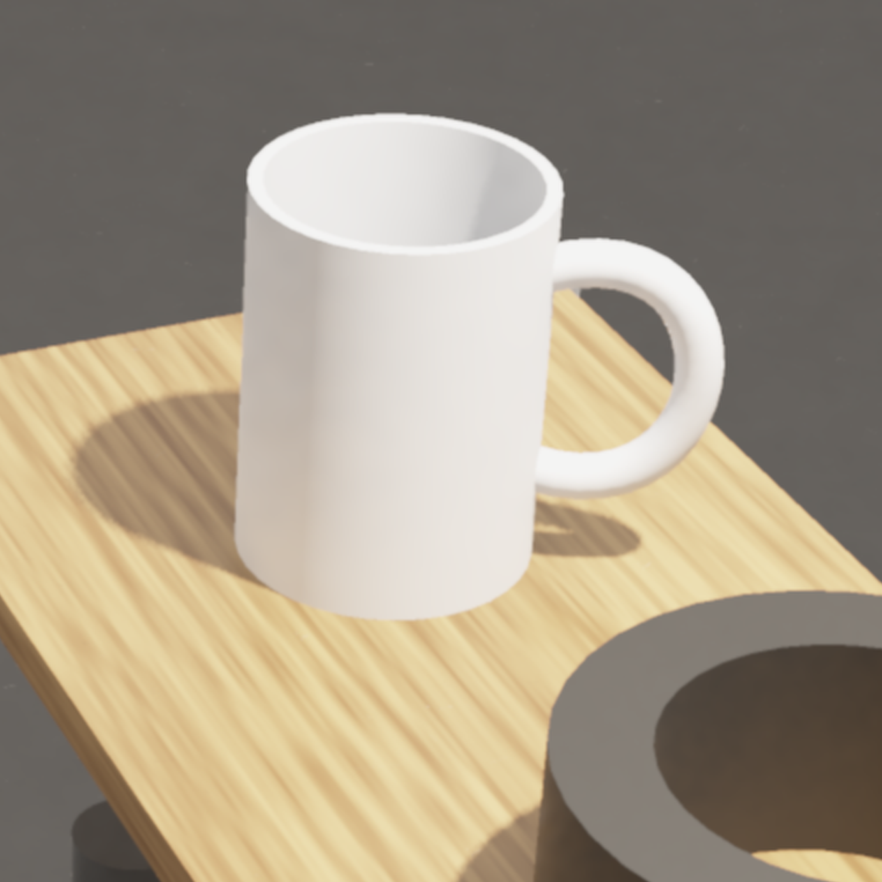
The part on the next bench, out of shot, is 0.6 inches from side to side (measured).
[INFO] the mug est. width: 4 inches
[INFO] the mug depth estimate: 29.7 inches
